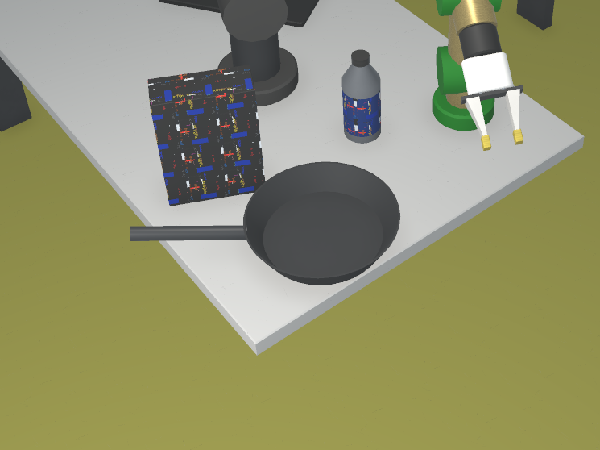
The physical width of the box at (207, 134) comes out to 0.15 metres.
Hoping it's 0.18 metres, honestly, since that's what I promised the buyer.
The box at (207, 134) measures 0.15 metres across.
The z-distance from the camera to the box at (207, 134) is 1.64 metres.
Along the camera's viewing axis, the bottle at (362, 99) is 1.77 metres out.
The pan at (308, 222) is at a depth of 1.69 metres.
